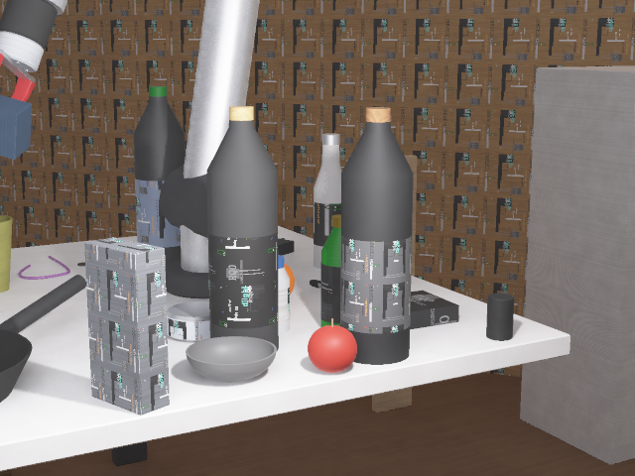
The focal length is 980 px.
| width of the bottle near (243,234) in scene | 0.084m |
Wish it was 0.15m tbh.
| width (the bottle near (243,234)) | 0.084m |
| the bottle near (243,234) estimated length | 0.282m |
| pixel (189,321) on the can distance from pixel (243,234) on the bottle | 0.164m |
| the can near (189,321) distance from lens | 1.276m |
